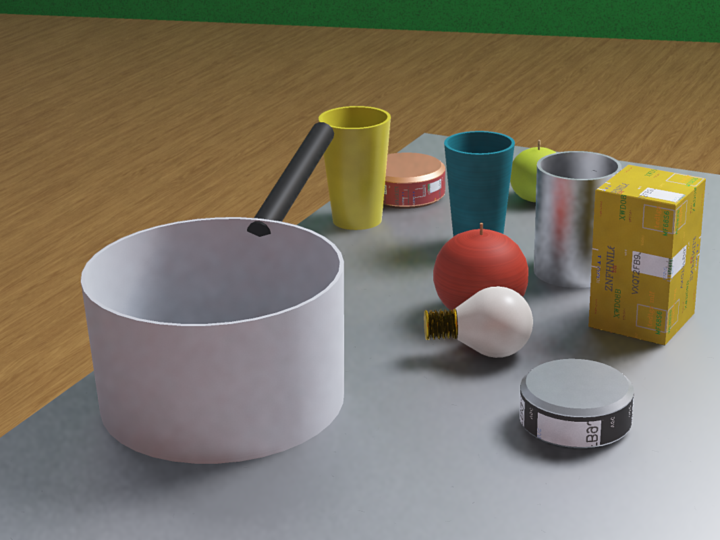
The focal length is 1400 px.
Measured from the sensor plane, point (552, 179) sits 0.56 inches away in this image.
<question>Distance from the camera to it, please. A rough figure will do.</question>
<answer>I think there's been a mix-up: it looks like 50 inches, not 0.56 inches.</answer>
